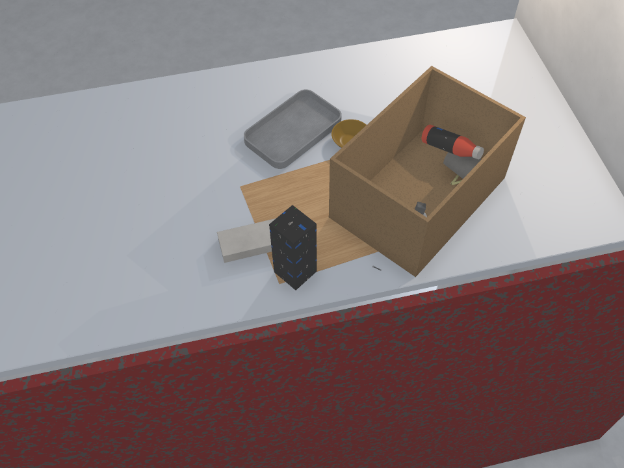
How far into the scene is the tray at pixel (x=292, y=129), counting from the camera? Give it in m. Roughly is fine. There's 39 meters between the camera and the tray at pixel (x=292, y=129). I think there's been a mix-up: it looks like 1.9 meters, not 39 meters.
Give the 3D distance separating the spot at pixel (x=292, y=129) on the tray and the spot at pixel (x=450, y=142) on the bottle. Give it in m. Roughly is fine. 0.4 meters
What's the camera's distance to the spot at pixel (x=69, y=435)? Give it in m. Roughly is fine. 1.2 meters
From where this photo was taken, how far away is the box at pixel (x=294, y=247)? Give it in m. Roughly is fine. 1.5 meters
